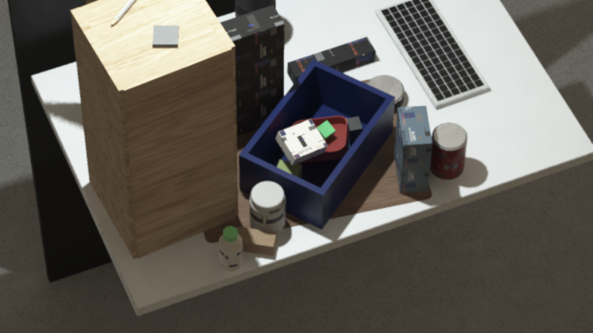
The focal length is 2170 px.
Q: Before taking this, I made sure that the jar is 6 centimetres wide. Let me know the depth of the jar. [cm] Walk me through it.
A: Physical span ≈ 6.0 cm, as given
Edges: (249, 207), (285, 207)
Span in pixels = 285 - 249 = 36 px
Distance = focal length * physical span / span in pixels = 2170 * 6.0 / 36 = 361.7 cm
